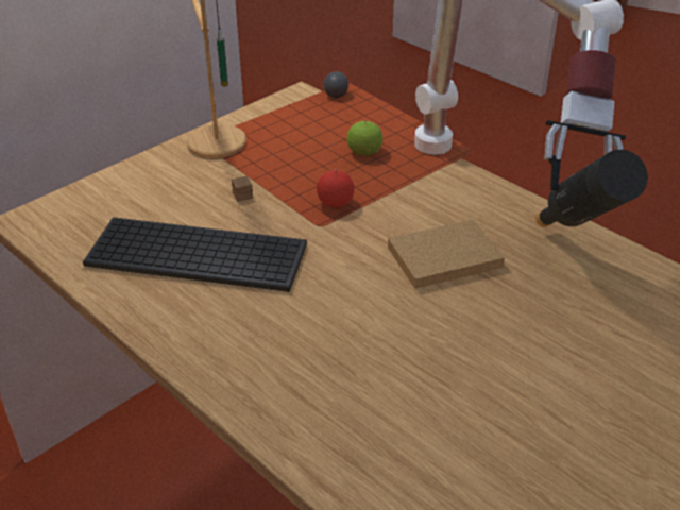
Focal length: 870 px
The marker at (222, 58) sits 1.5 metres from the camera.
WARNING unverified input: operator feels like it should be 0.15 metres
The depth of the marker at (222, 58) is 1.5 metres.
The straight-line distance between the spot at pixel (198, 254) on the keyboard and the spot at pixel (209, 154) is 0.33 metres.
